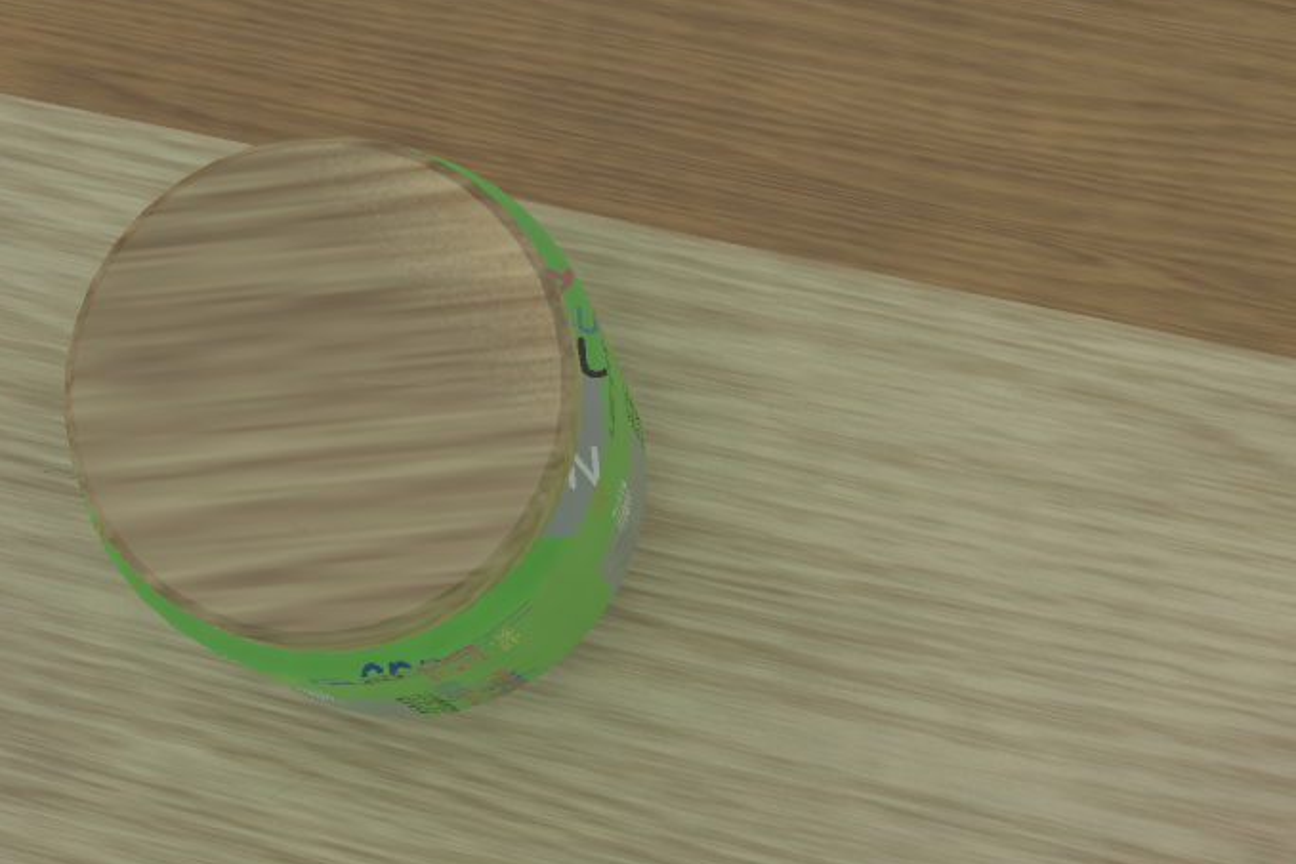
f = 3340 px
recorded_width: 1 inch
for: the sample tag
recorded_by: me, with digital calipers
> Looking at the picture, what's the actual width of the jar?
3.4 inches
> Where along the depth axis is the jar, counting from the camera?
20.1 inches
